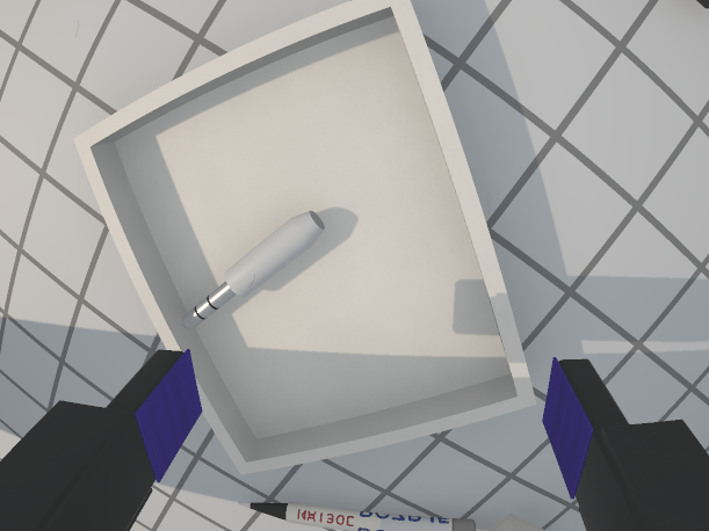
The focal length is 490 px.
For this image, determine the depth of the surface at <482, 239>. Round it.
15cm
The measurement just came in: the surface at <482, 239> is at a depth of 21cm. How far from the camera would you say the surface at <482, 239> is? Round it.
21cm
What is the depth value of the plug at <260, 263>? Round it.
23cm
